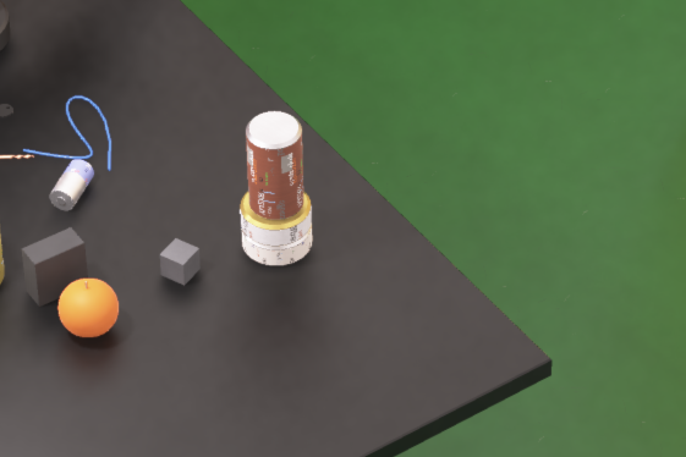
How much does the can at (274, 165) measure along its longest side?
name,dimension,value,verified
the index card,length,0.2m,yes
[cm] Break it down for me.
Depth ≈ 377.2 cm
Opposite edges: (272, 111), (277, 219)
Size in pixels = √((277 − 272)² + (219 − 111)²) = 108 px
Focal length ≈ 3180 px
Actual size = depth × size in pixels / focal length = 377.2 × 108 / 3180 = 12.8 cm
